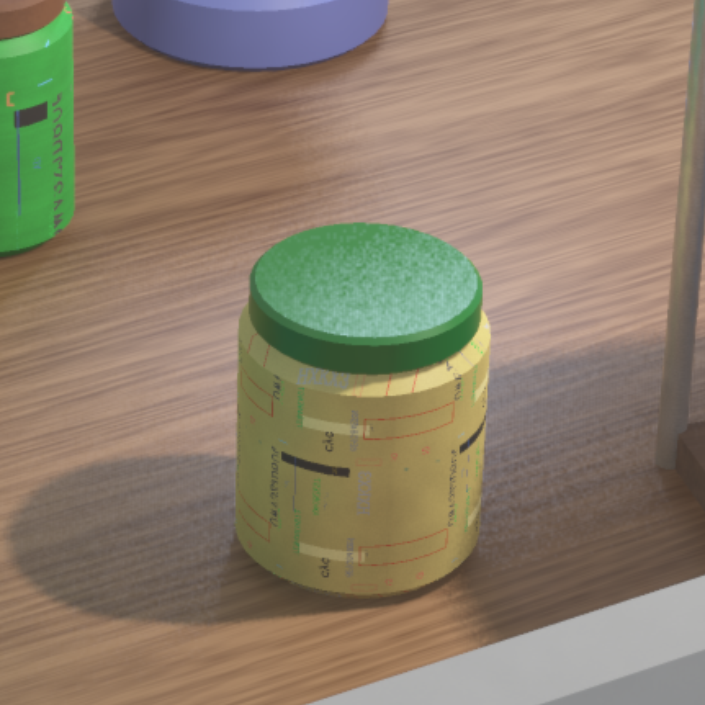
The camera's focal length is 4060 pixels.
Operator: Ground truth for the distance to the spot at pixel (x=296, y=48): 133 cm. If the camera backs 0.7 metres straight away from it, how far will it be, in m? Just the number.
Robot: 2.03
